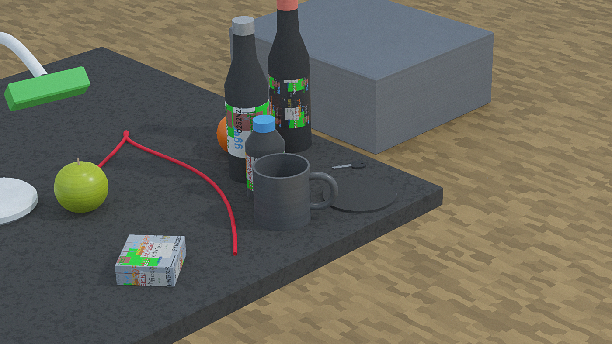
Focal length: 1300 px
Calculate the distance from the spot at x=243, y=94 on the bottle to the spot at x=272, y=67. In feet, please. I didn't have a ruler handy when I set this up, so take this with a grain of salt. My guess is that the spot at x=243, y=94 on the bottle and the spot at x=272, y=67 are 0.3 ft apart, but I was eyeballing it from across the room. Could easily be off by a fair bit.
Close to 0.4 ft.
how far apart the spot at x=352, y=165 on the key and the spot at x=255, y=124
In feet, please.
Around 0.6 ft.
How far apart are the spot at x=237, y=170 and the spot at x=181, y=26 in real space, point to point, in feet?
My estimate is 8.1 ft.
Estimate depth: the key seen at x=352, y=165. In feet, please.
Somewhere near 6.1 ft.
